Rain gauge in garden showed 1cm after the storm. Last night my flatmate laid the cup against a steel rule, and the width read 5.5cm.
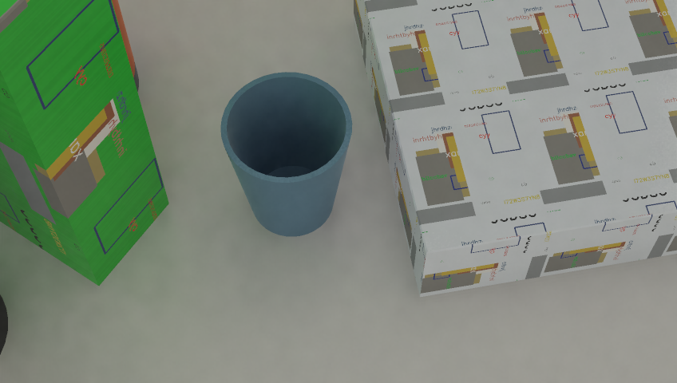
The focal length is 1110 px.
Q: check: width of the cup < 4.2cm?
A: No
